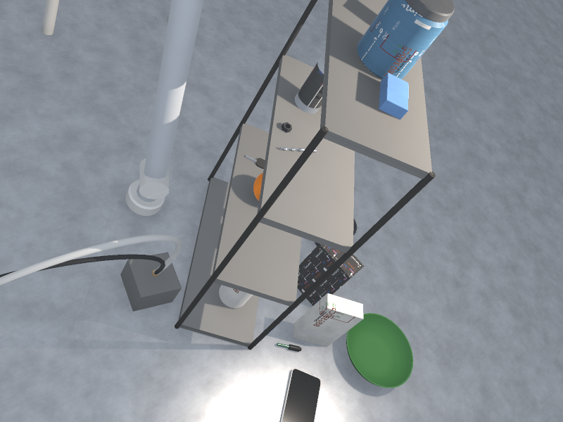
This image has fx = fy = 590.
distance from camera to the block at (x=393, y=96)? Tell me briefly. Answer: 829 mm from the camera.
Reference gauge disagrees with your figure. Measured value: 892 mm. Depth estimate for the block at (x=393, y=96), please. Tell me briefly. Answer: 892 mm.
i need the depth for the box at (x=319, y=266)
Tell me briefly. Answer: The depth is 1437 mm.
